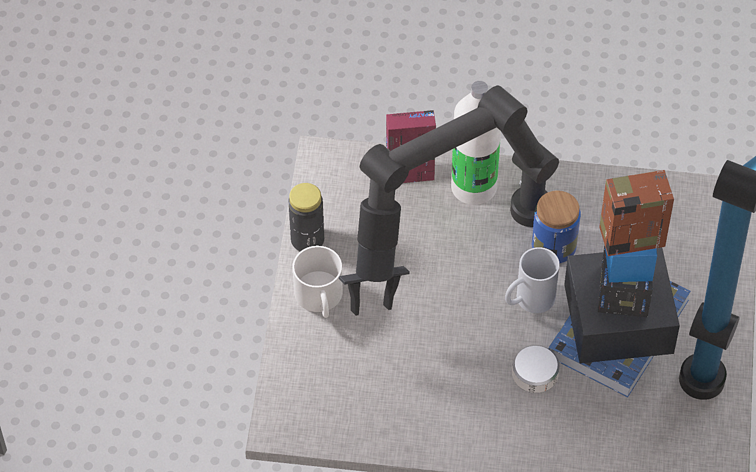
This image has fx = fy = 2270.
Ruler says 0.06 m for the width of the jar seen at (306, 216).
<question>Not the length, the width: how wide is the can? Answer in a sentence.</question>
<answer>The physical width of the can comes out to 0.08 m.</answer>
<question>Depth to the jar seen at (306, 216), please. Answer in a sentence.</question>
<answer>The camera is separated from the jar seen at (306, 216) by 4.02 m.</answer>
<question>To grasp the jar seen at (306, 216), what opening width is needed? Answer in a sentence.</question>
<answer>The width across the jar seen at (306, 216) works out to 0.06 m.</answer>
